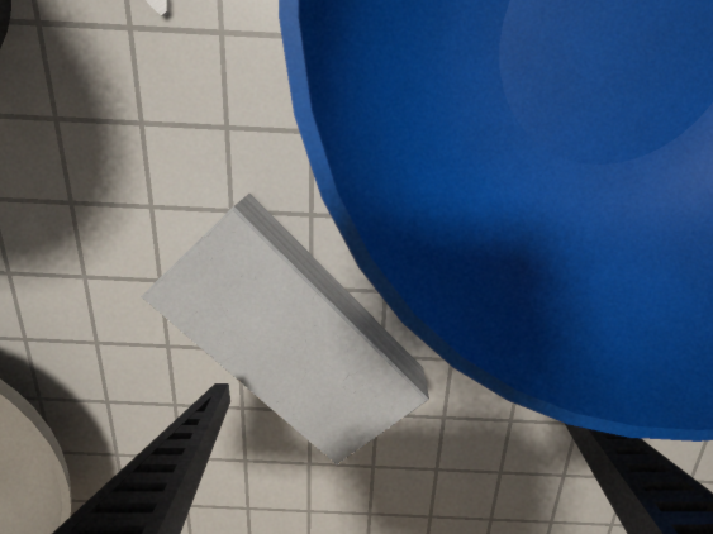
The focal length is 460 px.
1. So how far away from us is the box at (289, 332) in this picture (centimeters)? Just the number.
14
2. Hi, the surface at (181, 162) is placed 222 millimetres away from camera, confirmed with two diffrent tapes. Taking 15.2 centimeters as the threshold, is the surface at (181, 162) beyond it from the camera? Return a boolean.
True
